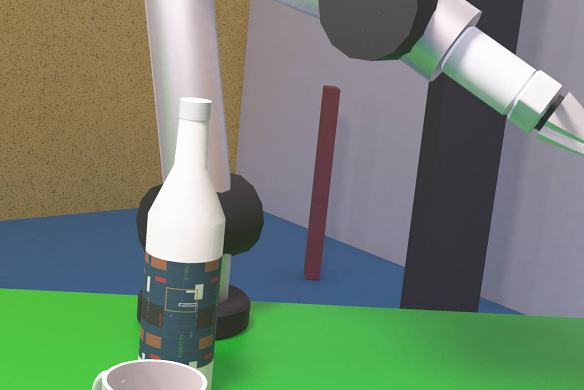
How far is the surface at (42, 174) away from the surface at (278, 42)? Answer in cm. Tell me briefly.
roughly 114.9 cm

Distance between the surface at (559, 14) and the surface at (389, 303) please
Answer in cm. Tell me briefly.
Around 110.7 cm, point to point.

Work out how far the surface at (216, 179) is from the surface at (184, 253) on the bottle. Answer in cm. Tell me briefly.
Somewhere around 22.2 cm.

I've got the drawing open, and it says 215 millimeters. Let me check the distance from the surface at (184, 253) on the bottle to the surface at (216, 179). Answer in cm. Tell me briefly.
21.5 cm, going by the figure you gave.

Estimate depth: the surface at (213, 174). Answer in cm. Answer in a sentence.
The depth is 113.4 cm.

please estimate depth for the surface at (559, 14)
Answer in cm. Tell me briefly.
317.6 cm from the camera.

